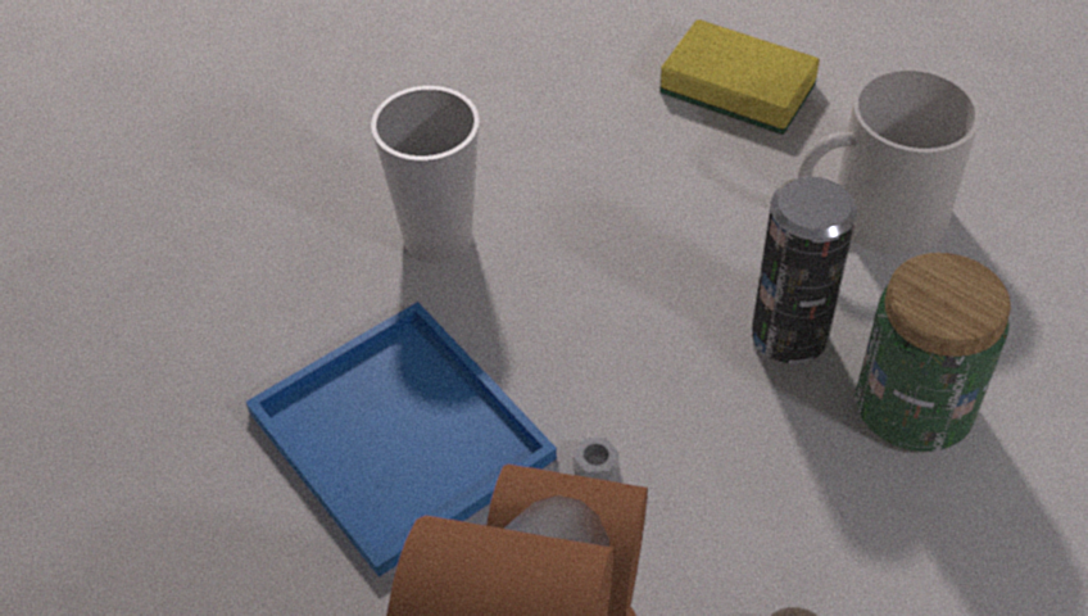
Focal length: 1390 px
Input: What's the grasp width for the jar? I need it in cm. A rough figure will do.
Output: 8 centimetres
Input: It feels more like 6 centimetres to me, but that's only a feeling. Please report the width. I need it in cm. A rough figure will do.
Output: 8 centimetres
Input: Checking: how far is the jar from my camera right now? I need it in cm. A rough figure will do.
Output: 82 centimetres
